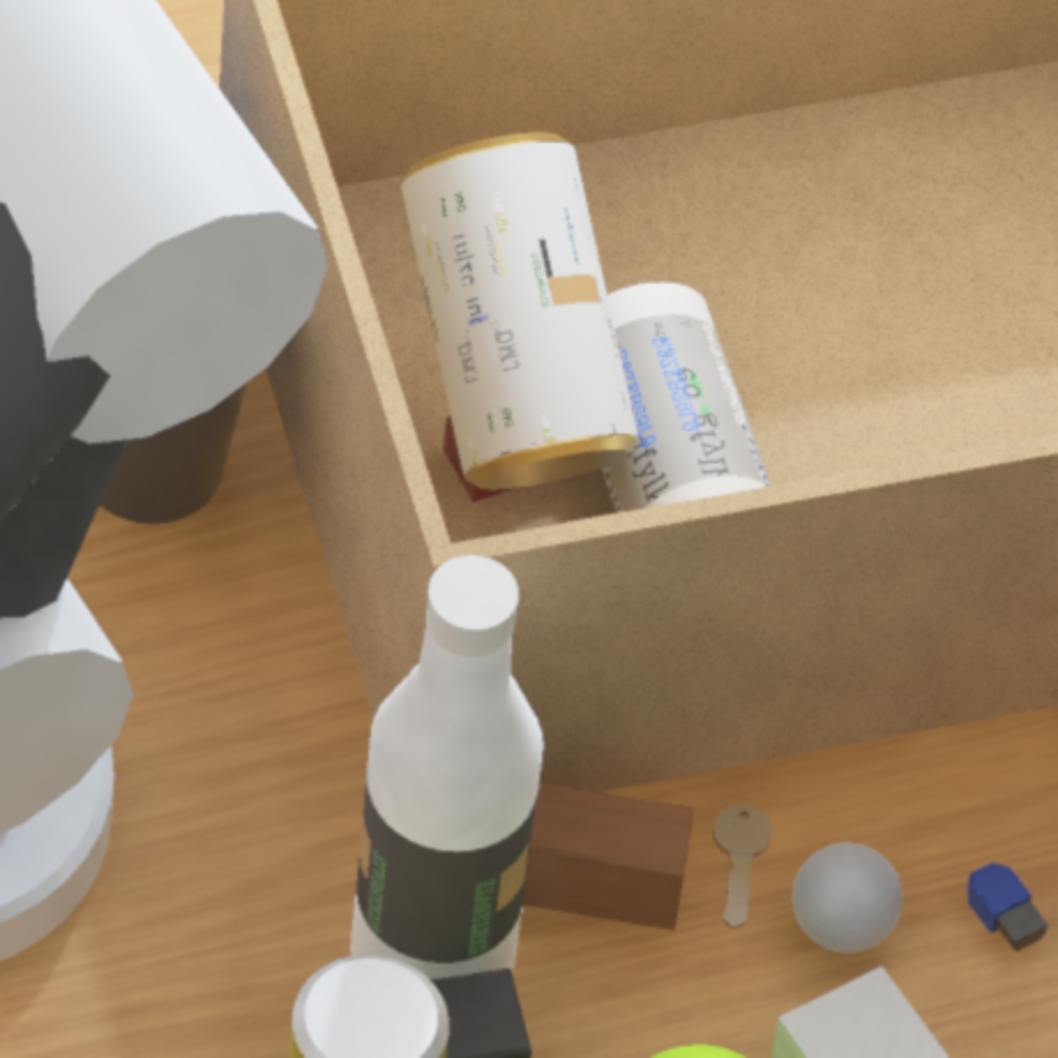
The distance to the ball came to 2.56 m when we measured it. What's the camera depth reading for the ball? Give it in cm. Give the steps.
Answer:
Depth ≈ 256.0 cm, as given
So the depth is 256.0 cm.
